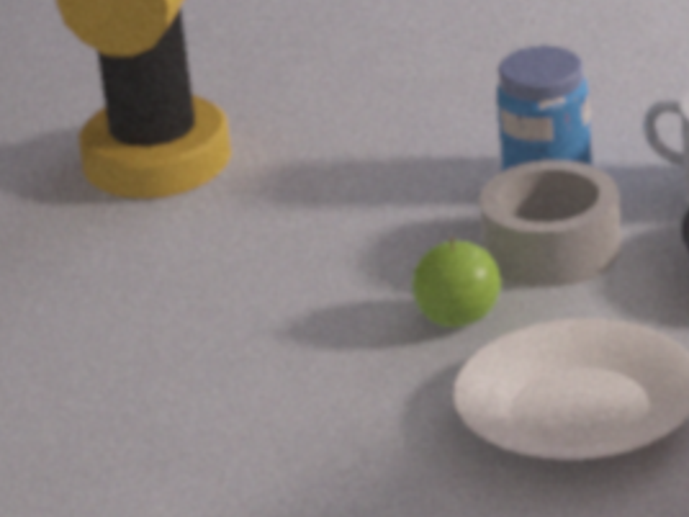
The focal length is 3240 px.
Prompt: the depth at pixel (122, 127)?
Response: 2.55 metres

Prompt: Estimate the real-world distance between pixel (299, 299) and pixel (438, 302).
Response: 0.13 metres

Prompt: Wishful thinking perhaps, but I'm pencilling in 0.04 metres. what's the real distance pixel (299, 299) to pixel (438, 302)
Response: 0.13 metres

